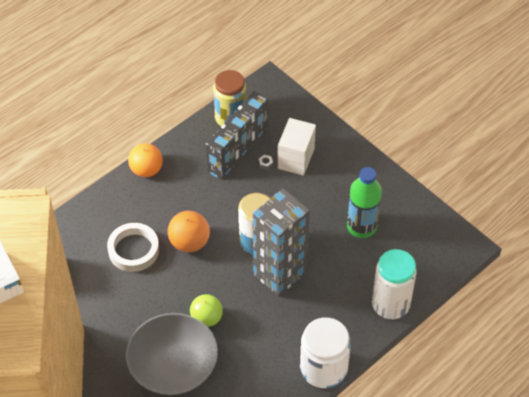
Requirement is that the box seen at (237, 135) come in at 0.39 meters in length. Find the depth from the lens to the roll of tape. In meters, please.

2.39

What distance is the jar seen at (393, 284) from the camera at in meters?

2.18

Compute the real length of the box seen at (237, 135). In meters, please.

0.19

